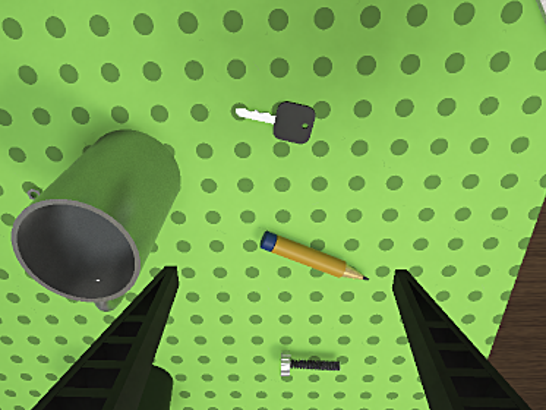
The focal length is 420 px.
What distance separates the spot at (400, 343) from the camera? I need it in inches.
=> About 15.8 in
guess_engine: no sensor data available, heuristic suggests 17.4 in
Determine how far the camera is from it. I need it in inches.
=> About 15.8 in
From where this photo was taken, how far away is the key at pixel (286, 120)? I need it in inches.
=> About 11.7 in
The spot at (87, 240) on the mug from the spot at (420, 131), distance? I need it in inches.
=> About 9.5 in
